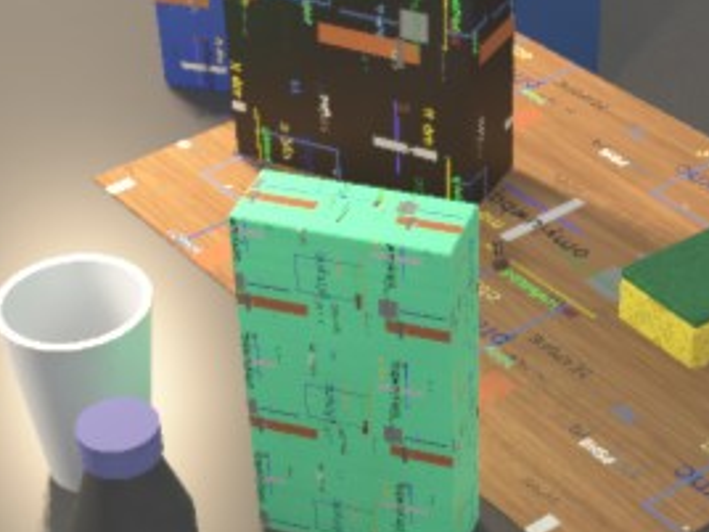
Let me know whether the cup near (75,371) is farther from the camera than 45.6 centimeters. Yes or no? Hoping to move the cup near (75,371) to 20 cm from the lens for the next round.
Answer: Yes.
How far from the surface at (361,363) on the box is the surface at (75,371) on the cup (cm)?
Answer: 13.2 centimeters.
